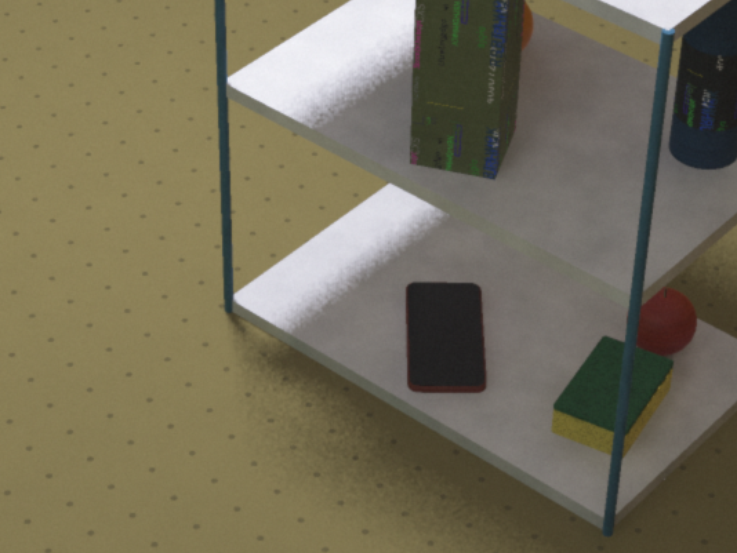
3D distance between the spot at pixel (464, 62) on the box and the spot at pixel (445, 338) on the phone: 0.36 metres
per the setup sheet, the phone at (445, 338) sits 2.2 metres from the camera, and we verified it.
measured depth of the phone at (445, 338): 2.2 metres
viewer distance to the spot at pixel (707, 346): 2.21 metres
